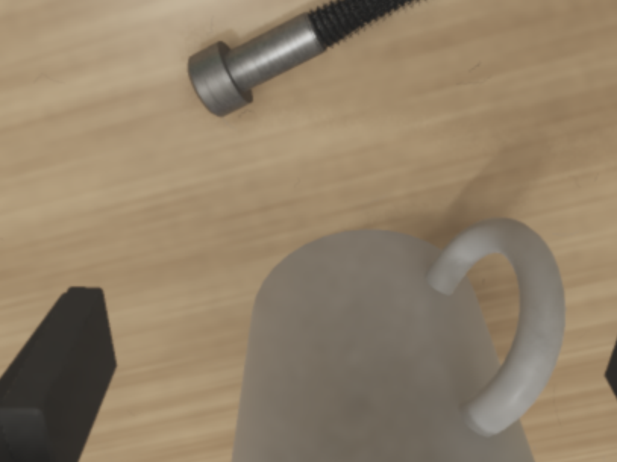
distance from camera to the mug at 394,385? 14.9 cm
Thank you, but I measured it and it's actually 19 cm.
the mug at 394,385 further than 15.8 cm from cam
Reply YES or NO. YES
